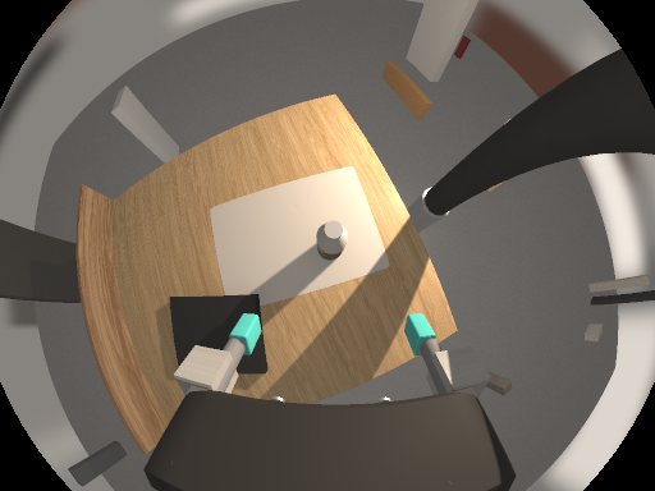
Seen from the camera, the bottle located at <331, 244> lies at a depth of 381 millimetres.
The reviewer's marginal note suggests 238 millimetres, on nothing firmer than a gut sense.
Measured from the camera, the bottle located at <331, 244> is 381 millimetres away.
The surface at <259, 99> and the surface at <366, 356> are 1989 millimetres apart.
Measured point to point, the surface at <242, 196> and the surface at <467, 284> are 1460 millimetres apart.
